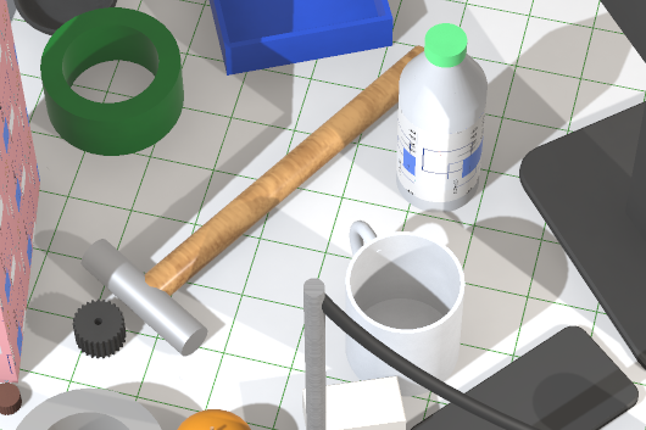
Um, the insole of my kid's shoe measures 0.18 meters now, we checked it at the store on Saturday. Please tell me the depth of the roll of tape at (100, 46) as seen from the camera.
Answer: Roughly 1.91 meters
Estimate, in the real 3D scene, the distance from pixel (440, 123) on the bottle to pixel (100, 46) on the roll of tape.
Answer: Roughly 0.32 meters
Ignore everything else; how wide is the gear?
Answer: Roughly 0.04 meters
